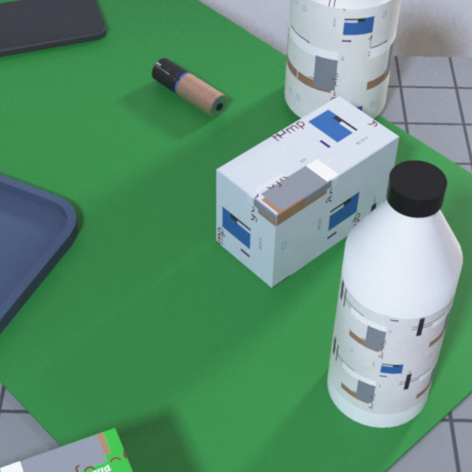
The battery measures 2 cm across.
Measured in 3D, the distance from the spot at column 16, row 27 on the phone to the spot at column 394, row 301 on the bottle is 51 cm.
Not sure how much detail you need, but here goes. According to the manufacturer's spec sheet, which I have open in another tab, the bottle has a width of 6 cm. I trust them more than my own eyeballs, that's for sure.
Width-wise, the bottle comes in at 6 cm.
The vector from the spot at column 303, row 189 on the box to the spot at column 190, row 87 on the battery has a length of 19 cm.
